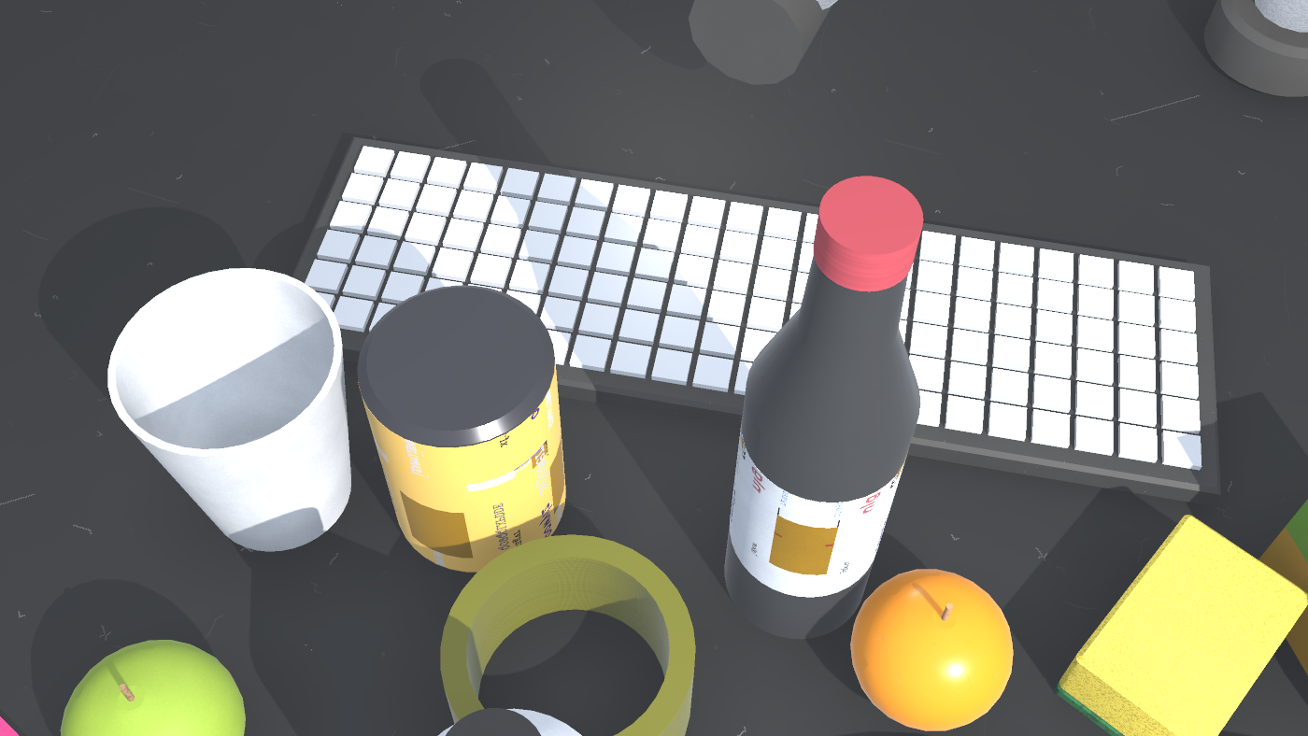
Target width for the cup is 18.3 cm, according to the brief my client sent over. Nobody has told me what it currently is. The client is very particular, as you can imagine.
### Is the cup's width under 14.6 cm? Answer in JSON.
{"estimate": true}

